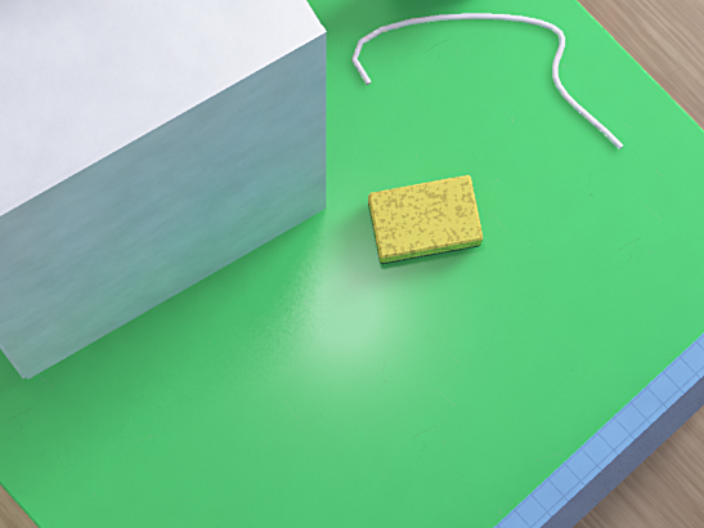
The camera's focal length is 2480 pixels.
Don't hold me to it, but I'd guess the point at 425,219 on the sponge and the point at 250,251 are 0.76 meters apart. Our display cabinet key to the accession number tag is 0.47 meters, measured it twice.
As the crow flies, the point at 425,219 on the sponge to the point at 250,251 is 0.16 meters.
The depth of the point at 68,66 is 1.72 meters.
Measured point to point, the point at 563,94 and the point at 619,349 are 0.24 meters apart.
